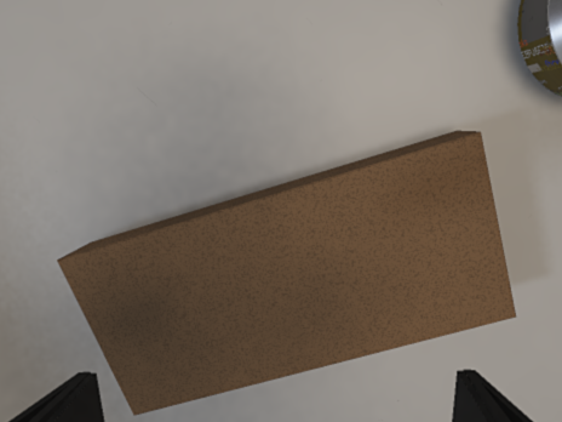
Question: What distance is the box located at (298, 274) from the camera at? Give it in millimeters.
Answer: 195 mm

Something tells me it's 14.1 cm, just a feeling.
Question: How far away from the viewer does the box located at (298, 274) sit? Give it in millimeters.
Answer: 195 mm

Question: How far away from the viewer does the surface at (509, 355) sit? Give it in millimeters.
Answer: 230 mm

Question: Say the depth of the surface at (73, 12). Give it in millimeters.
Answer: 208 mm

